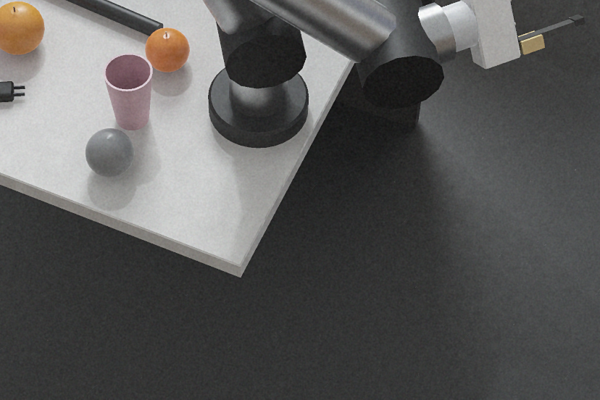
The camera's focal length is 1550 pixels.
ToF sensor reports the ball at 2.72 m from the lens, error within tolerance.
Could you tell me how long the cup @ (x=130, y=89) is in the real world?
0.14 m

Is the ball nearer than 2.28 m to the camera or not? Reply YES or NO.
NO

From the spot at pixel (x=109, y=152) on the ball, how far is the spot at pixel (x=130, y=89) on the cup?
0.12 m

